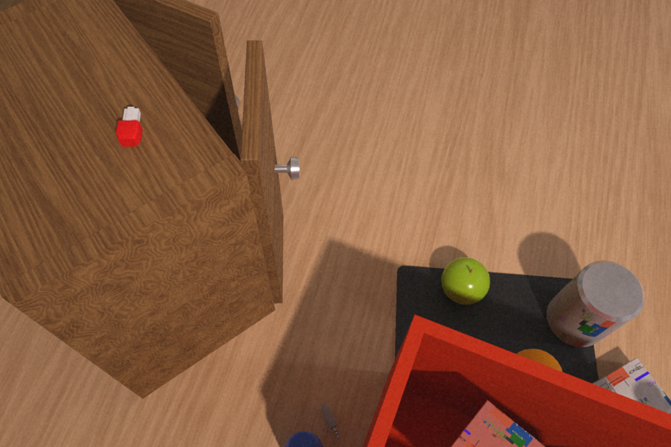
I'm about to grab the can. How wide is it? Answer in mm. 74 mm.
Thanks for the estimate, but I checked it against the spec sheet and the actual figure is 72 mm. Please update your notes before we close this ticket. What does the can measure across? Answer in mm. 72 mm.
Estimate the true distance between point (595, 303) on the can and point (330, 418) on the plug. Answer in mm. 319 mm.
